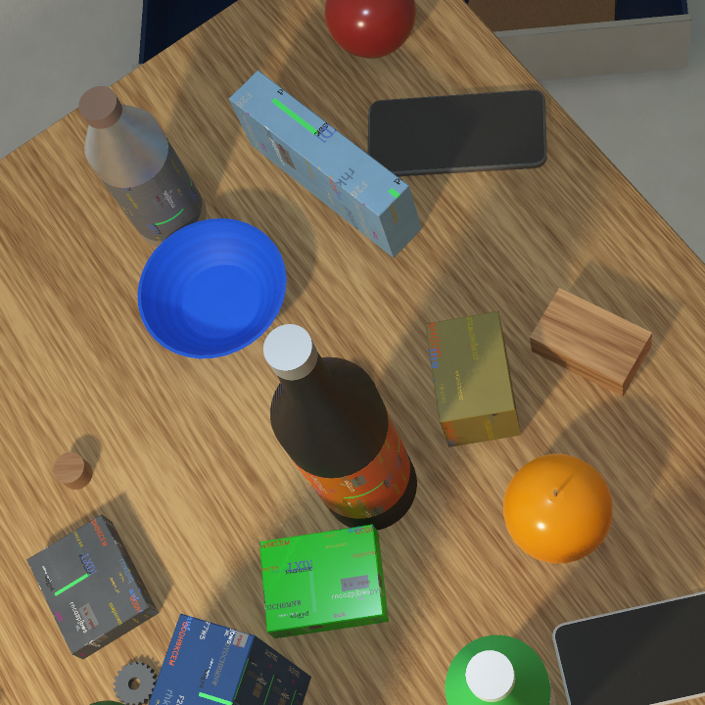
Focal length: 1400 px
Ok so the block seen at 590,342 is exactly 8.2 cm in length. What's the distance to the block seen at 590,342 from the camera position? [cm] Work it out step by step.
Real size = 8.2 cm (your figure)
Endpoints: (542, 317), (640, 366)
Size in pixels = √((640 - 542)² + (366 - 317)²) = 110 px
Distance = focal length · real size / size in pixels = 1400 · 8.2 / 110 = 104.4 cm
